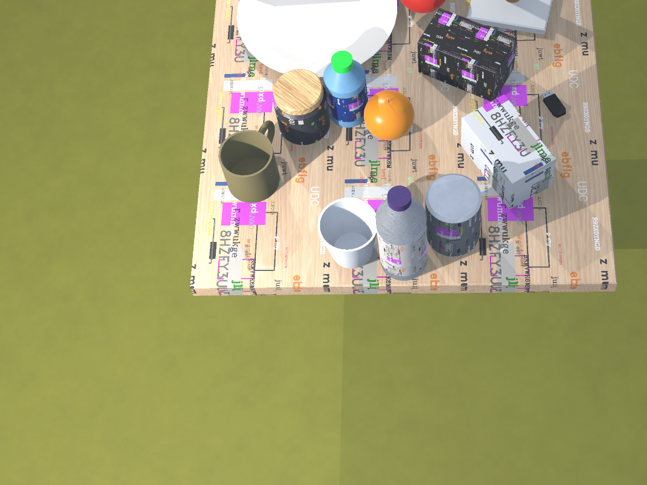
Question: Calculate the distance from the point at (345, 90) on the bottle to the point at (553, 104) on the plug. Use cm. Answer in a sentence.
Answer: A string stretched from the point at (345, 90) on the bottle to the point at (553, 104) on the plug would measure 31cm.

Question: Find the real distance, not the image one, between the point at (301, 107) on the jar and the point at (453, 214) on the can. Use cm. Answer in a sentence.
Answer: The straight-line distance between the point at (301, 107) on the jar and the point at (453, 214) on the can is 28cm.

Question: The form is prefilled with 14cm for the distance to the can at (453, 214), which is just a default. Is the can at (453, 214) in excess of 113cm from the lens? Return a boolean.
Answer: true

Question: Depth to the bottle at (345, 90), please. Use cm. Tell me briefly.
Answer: The scene depth at the bottle at (345, 90) is 158cm.

